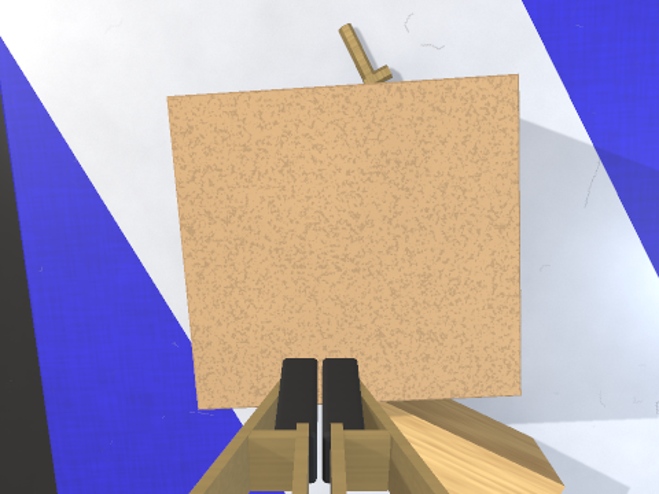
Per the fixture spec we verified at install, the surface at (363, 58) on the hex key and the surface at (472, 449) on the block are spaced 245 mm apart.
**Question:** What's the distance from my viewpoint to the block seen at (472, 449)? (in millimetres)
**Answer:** 332 mm

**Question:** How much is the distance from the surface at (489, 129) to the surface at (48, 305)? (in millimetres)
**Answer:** 311 mm

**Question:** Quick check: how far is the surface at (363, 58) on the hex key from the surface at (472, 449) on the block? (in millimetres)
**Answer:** 245 mm

